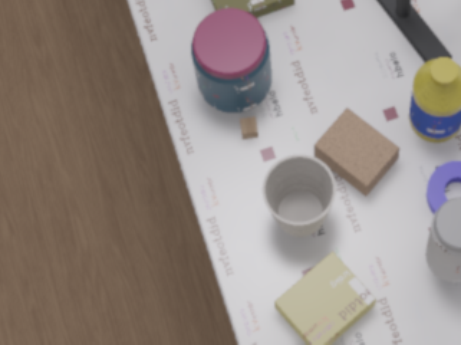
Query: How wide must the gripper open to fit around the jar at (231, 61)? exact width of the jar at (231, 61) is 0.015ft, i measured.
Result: About 0.3ft, going by the photo. Is 0.015ft a typo?
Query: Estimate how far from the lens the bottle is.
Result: about 5.4ft
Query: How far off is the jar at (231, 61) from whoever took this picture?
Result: about 5.4ft
